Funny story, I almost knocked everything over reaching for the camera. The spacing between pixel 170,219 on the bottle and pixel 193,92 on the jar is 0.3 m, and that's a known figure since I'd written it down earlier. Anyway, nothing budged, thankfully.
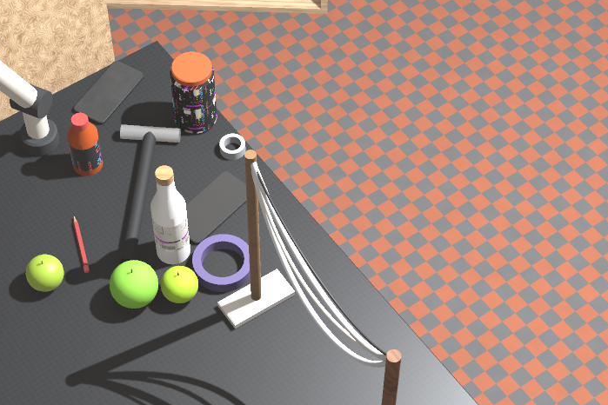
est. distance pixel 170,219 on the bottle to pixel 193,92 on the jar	0.3 m
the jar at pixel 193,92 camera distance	2.8 m
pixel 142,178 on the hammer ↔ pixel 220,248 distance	0.2 m
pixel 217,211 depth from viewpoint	2.8 m
